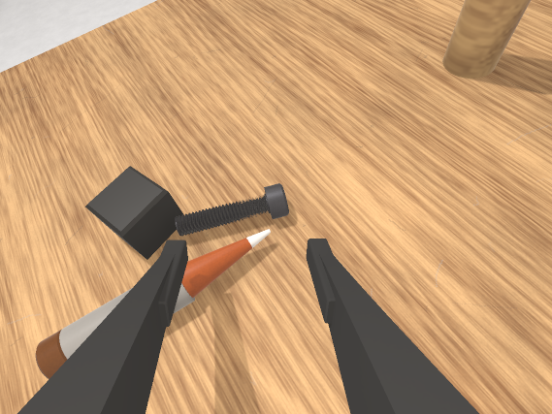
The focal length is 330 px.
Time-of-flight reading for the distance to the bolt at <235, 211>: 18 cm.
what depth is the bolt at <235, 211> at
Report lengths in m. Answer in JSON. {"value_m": 0.18}
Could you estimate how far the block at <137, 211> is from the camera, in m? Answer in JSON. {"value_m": 0.163}
